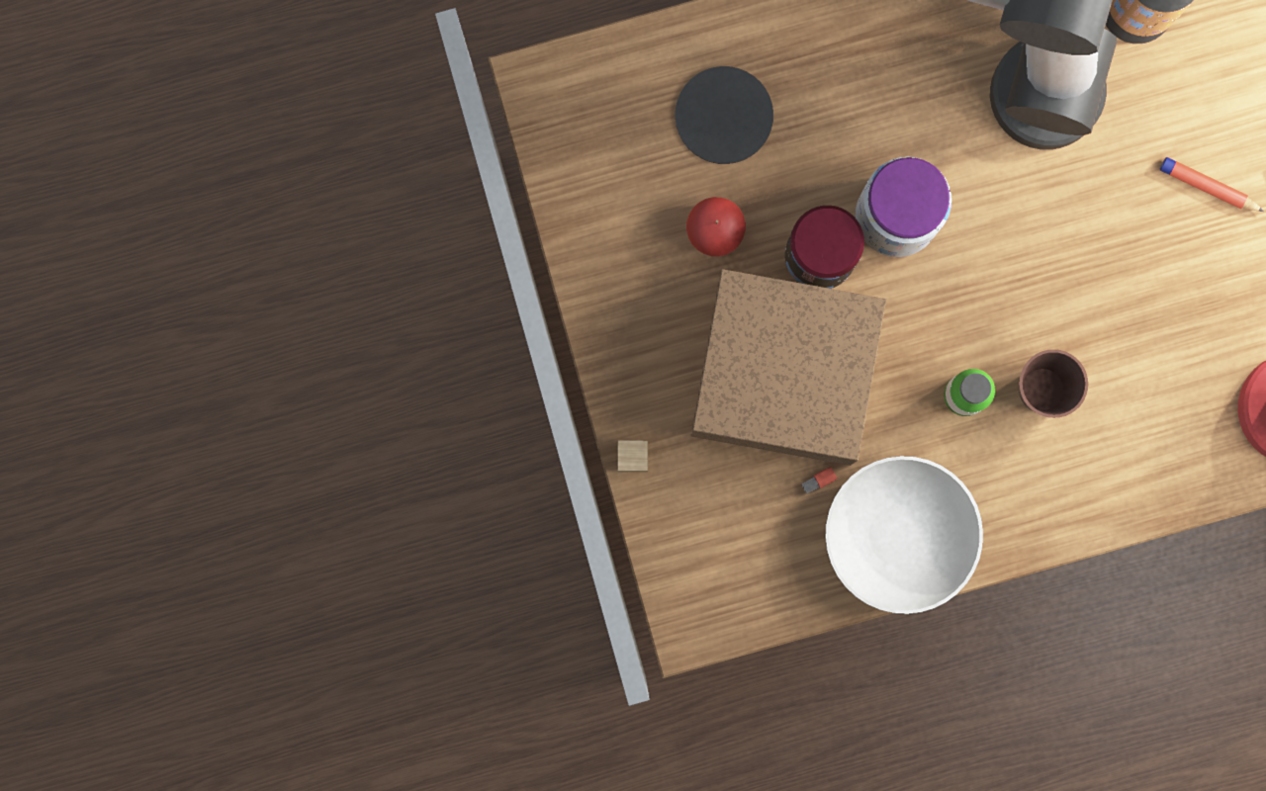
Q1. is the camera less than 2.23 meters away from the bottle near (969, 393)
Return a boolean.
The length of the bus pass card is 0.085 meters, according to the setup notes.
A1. false

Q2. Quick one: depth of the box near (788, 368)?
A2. about 2.67 meters

